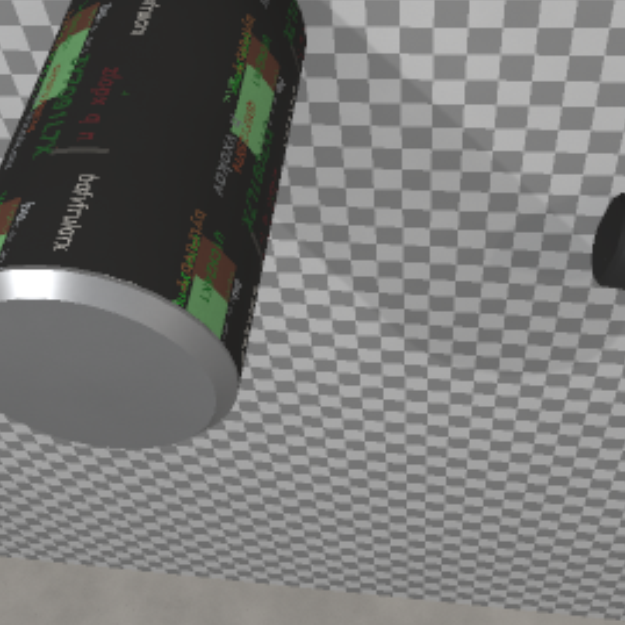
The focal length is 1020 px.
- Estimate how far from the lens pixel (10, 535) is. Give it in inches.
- About 24.3 inches
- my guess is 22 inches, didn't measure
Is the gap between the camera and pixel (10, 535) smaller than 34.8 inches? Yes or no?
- Yes
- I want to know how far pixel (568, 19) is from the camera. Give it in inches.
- About 10.7 inches
